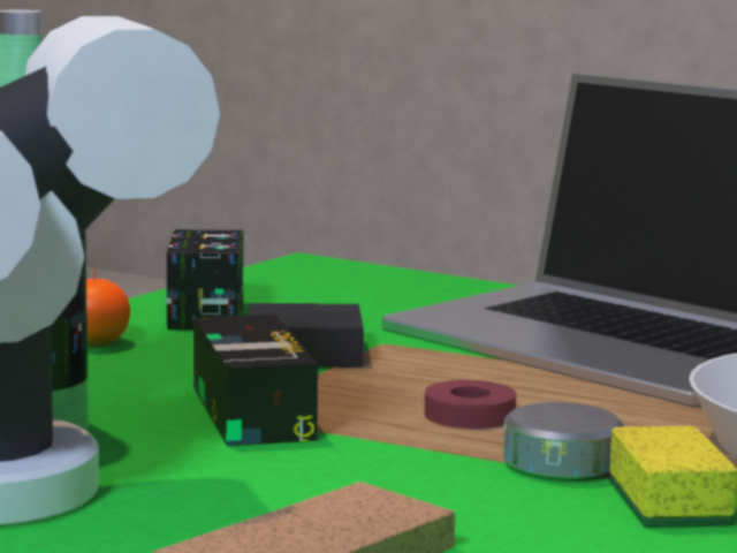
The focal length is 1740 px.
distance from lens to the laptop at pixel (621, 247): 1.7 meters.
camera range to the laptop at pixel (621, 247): 1.7 meters
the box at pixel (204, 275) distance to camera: 1.58 meters
